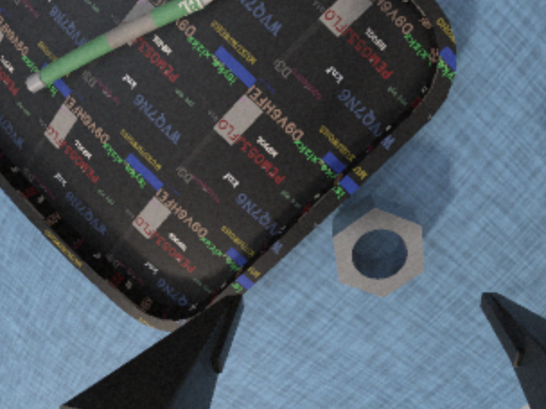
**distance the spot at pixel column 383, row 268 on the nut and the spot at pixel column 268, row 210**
About 5 centimetres

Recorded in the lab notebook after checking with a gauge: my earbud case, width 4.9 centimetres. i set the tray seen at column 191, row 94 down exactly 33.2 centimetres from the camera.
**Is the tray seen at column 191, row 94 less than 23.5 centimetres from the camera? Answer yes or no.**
No

